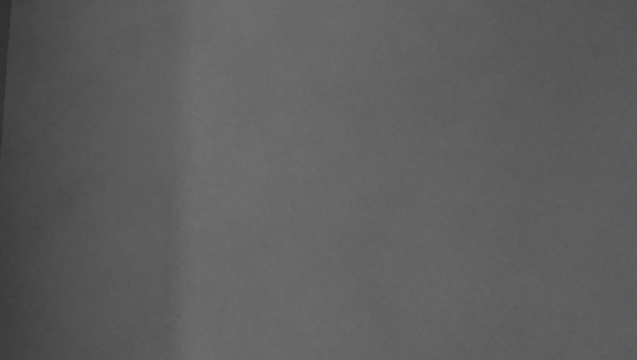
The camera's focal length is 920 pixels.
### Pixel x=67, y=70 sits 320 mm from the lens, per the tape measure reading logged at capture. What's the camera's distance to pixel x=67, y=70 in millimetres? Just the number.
320

